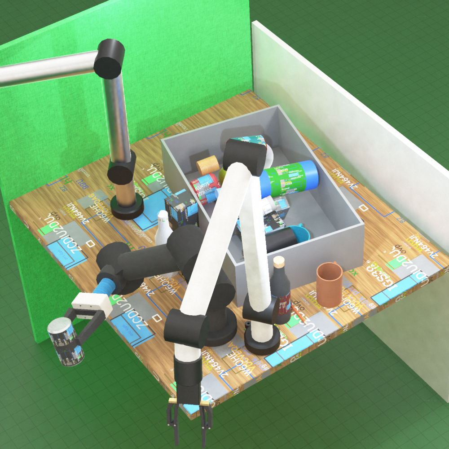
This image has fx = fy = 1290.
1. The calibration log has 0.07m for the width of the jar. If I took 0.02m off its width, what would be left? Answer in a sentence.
It works out to 0.05m.
